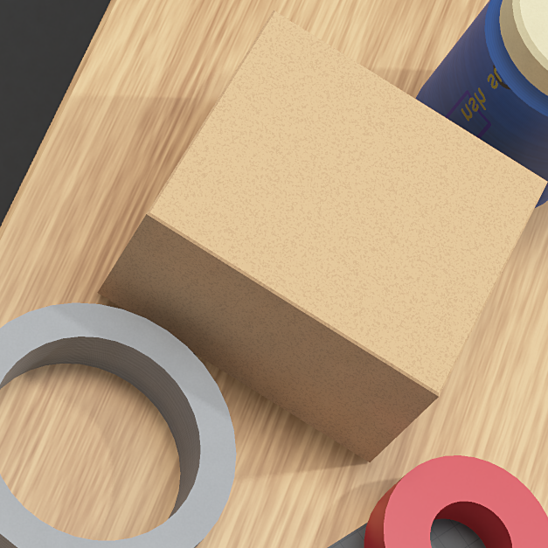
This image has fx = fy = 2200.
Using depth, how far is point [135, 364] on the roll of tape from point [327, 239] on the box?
82 millimetres

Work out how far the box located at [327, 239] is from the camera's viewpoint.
772 millimetres

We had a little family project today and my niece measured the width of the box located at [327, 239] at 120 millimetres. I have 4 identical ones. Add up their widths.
480 millimetres

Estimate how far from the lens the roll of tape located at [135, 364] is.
802 millimetres

